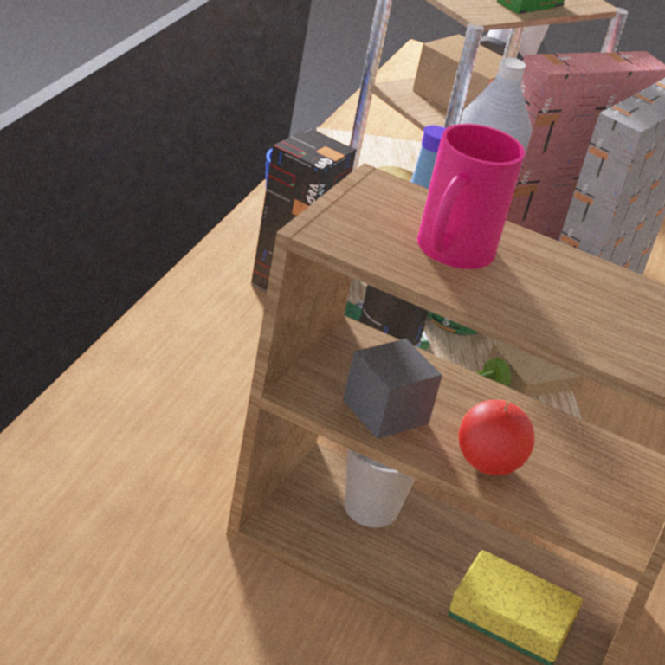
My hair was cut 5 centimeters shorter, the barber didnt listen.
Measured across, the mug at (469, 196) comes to 7 centimeters.
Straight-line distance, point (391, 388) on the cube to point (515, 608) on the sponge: 25 centimeters.
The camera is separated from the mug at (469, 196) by 99 centimeters.
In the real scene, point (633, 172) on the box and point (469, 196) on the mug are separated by 54 centimeters, point to point.
